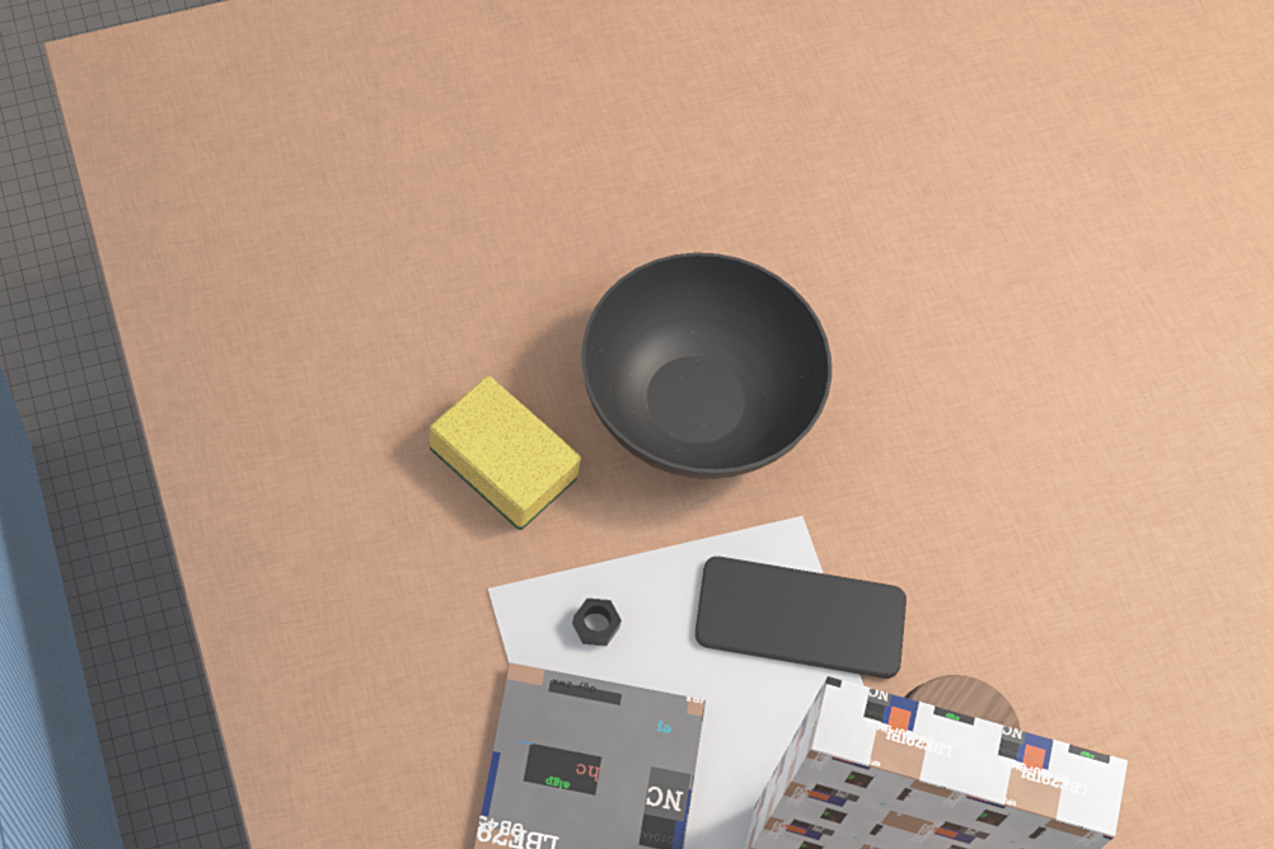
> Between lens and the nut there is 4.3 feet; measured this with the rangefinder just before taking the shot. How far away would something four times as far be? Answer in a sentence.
It works out to 17.2 feet.
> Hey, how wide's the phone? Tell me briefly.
0.2 feet wide.
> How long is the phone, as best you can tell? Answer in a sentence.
It's 0.4 feet long.
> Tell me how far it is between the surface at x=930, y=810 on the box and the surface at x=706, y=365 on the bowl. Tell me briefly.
1.4 feet
